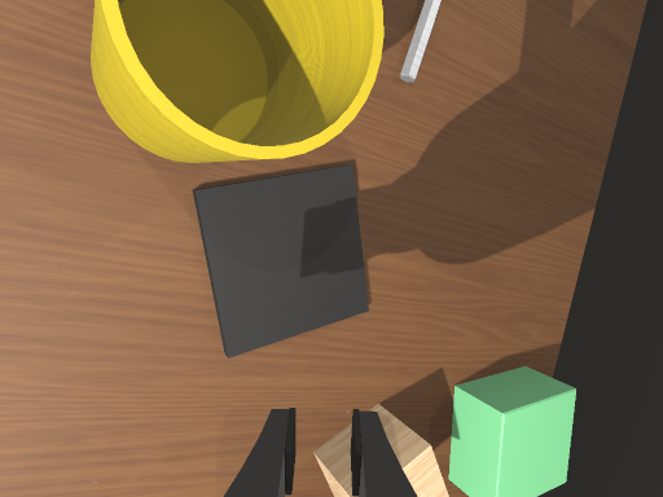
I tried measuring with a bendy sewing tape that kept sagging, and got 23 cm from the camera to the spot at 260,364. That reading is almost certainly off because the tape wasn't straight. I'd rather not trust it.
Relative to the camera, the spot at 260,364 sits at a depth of 20.6 cm.
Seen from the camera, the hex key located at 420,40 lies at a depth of 21.2 cm.
